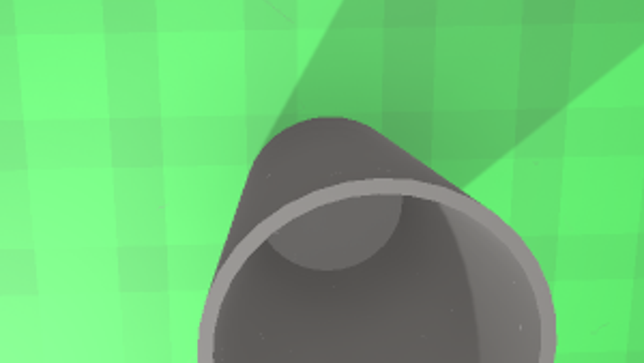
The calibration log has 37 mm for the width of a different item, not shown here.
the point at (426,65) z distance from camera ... 258 mm.
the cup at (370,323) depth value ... 241 mm.
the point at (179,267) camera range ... 268 mm.
